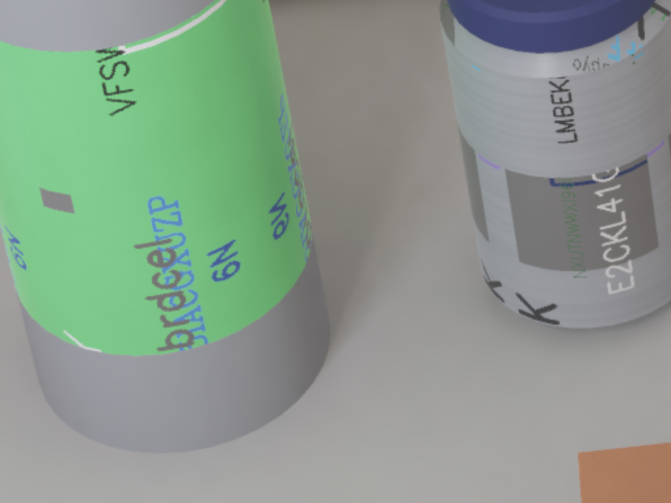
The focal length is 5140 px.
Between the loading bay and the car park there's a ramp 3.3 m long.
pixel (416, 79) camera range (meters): 1.6
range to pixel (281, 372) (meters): 1.49
